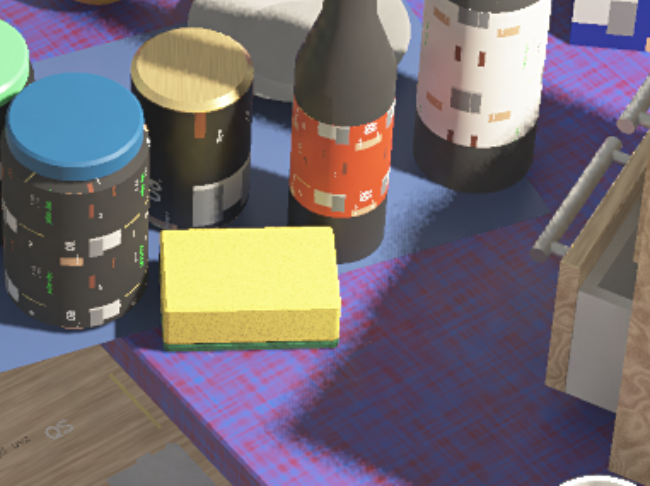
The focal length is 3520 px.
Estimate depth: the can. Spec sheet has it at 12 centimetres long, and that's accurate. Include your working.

Real span = 12.0 cm, as given
Edge pixels: (191, 28), (191, 229)
Apparent span = 229 - 28 = 201 px
Depth = focal length * real span / apparent span = 3520 * 12.0 / 201 = 210.1 cm
